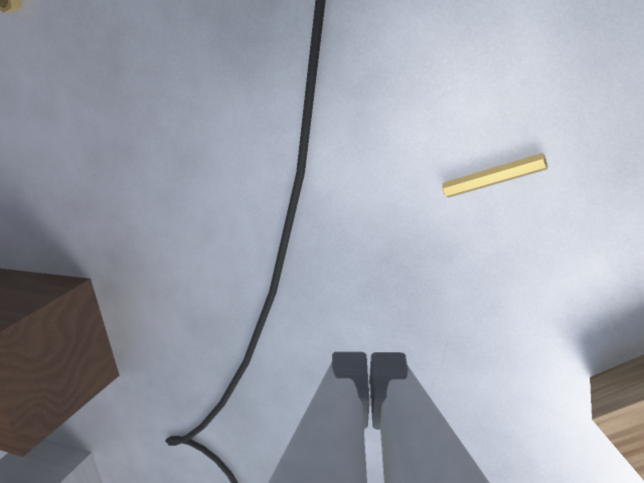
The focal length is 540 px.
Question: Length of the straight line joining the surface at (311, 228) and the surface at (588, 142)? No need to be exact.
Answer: 10 cm

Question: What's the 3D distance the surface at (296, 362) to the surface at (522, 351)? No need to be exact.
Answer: 10 cm

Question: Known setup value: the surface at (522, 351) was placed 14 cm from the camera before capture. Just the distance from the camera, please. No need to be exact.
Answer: 14 cm

